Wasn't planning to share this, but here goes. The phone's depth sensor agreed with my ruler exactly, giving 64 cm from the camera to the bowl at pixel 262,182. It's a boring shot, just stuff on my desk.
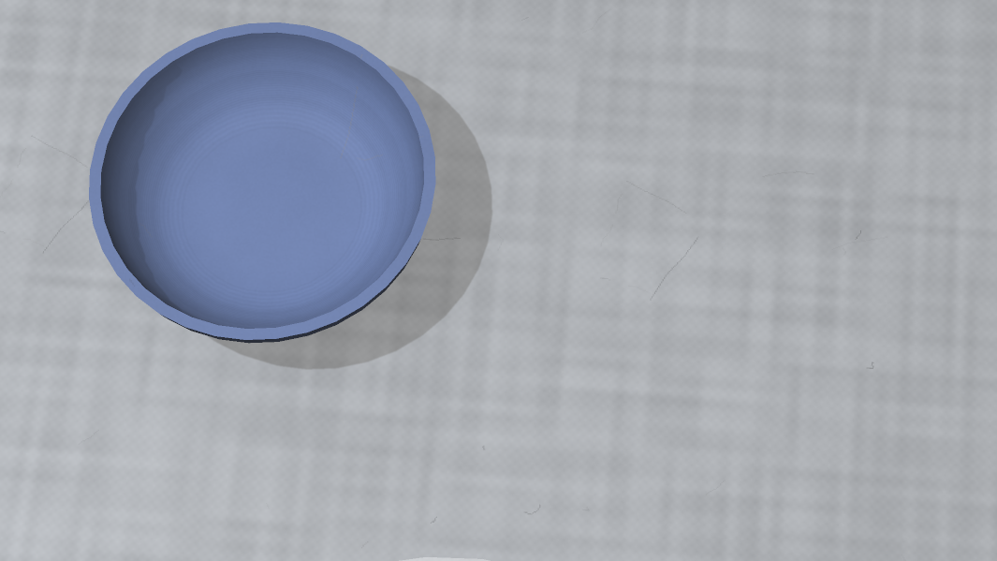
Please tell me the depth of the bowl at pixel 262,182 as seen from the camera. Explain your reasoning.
Depth = 64.0 cm (given)
Answer: 64.0 cm
